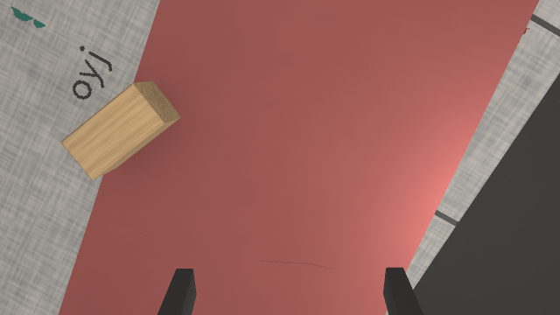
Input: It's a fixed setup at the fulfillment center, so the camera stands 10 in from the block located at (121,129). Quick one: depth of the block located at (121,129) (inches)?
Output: 10 in
